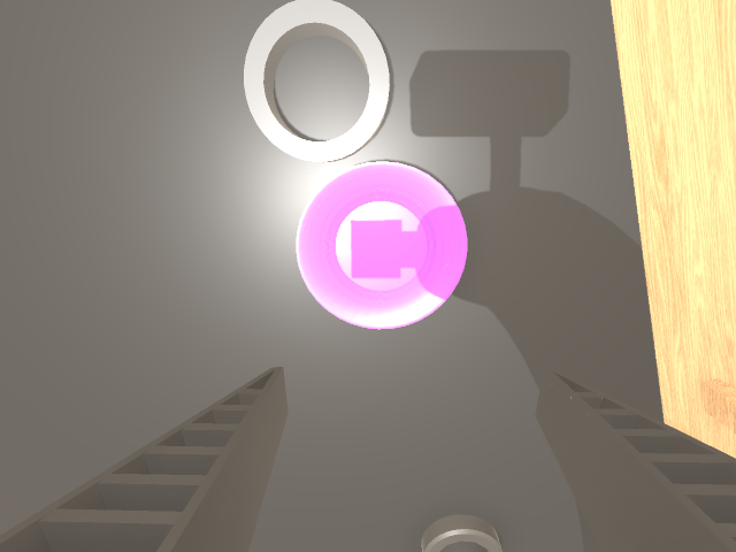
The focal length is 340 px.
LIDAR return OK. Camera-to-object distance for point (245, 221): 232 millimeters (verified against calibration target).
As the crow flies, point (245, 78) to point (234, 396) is 183 millimeters.
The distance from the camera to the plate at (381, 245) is 231 millimeters.
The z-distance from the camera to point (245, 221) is 232 millimeters.
